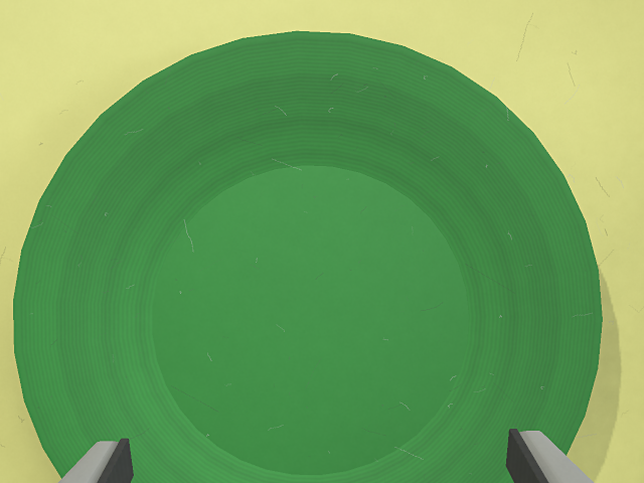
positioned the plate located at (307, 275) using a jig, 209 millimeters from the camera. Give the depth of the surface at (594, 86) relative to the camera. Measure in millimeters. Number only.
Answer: 208
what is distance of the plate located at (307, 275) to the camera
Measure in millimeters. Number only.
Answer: 209
